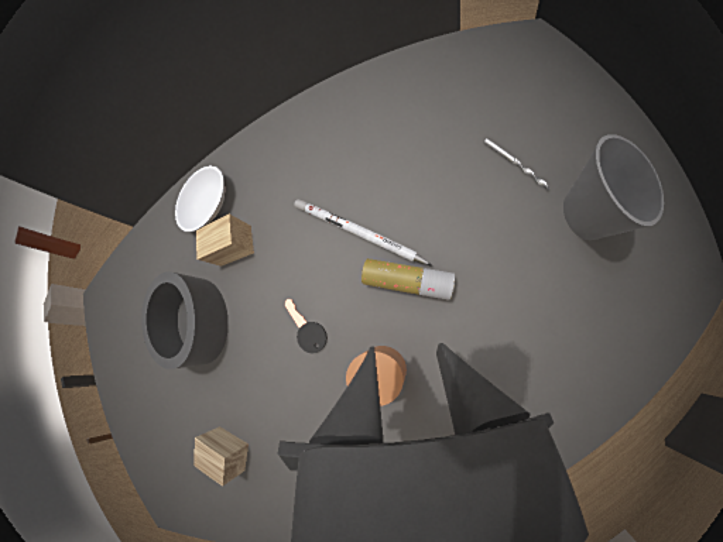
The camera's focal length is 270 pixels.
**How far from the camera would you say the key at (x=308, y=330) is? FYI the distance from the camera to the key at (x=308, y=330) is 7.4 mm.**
I think there's been a mix-up: it looks like 225 mm, not 7.4 mm.

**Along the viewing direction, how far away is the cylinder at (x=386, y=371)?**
Roughly 173 mm from the viewpoint.

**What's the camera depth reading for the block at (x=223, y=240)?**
It's 222 mm away.

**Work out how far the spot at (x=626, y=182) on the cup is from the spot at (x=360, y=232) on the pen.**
It's about 244 mm.

